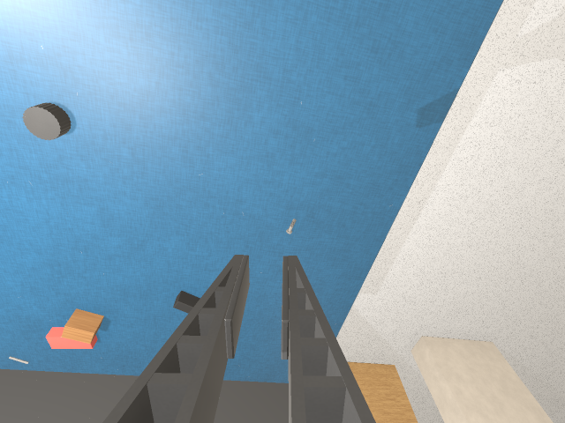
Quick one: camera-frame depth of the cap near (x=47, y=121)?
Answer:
about 12 inches
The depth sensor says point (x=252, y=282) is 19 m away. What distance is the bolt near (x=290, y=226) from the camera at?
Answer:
about 16.3 inches
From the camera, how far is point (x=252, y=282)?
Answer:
Roughly 18.7 inches. The 19 m figure must have the wrong number or unit.
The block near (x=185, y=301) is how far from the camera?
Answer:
about 18.2 inches
